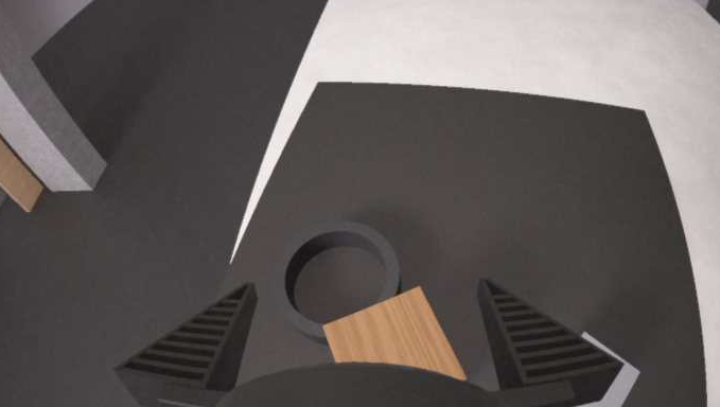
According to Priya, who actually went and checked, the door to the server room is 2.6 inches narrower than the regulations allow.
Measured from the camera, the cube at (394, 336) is 7.9 inches away.
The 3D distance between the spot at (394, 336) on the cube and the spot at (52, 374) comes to 53 inches.
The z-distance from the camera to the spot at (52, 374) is 34.8 inches.
